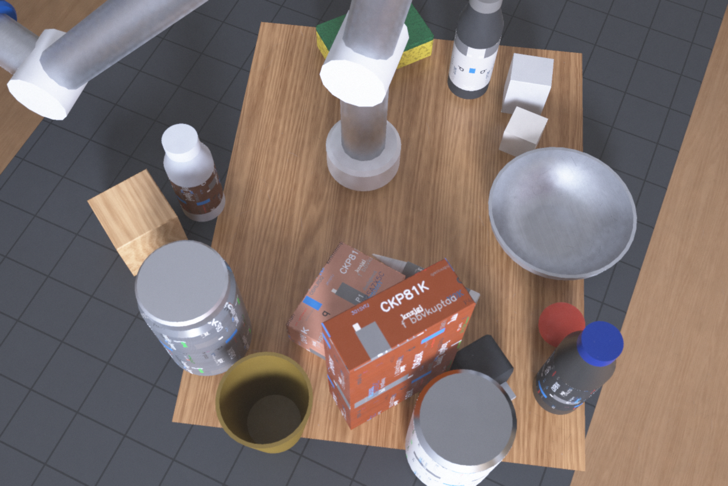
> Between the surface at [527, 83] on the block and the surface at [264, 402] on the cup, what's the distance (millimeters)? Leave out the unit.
388
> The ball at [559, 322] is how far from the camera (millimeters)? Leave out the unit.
653
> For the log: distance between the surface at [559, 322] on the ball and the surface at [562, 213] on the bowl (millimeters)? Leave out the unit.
129
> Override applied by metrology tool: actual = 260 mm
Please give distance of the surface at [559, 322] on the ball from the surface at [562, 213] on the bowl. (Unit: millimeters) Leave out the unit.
260
